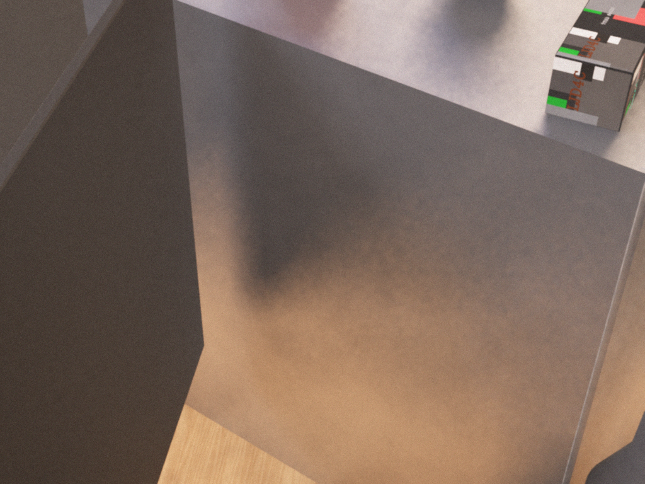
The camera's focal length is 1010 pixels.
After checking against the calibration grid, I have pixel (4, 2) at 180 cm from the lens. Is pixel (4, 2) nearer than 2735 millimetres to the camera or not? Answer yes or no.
yes
